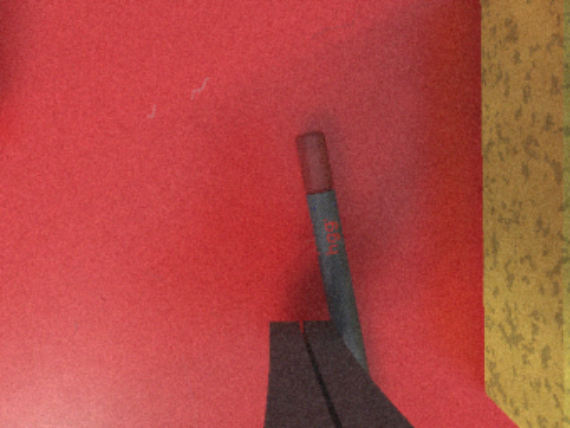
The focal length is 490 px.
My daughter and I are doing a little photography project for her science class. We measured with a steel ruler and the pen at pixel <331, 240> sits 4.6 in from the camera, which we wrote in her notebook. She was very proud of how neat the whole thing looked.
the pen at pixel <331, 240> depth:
4.6 in
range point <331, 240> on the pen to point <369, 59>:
1.8 in
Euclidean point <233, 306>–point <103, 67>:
2.6 in
